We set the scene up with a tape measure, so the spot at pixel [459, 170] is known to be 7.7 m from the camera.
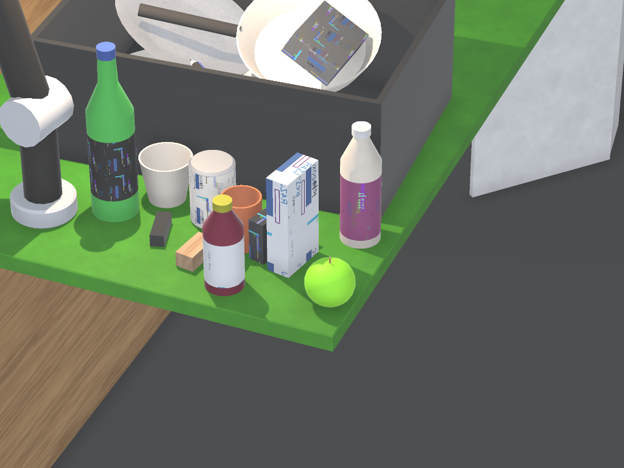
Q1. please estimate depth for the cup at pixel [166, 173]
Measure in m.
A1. approximately 5.1 m

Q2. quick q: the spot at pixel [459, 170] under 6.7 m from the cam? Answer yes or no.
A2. no

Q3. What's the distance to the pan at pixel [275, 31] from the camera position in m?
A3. approximately 5.4 m

